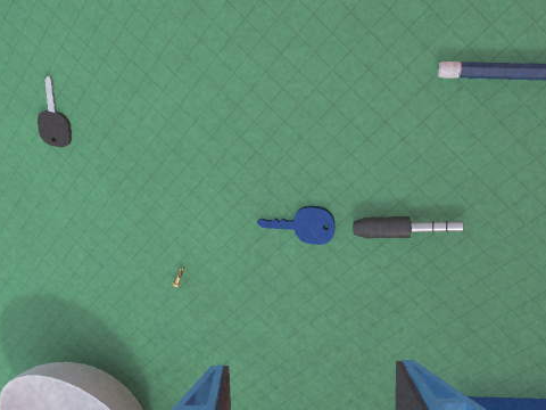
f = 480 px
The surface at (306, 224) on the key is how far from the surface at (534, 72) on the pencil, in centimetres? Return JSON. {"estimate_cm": 15.1}
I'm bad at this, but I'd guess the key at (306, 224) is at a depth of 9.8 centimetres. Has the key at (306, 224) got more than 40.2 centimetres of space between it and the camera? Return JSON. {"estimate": false}
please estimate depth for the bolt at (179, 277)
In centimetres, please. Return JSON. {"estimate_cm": 36.3}
